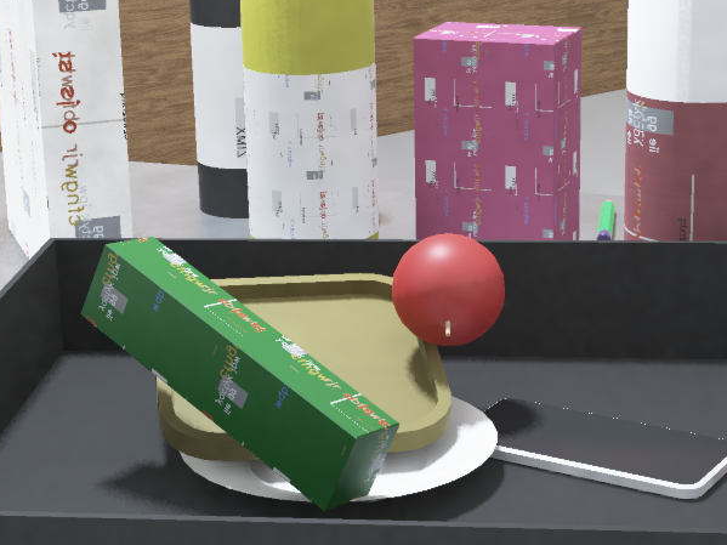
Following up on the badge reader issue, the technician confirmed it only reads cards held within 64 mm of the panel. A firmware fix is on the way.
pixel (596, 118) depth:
4594 mm
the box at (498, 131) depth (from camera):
1247 mm
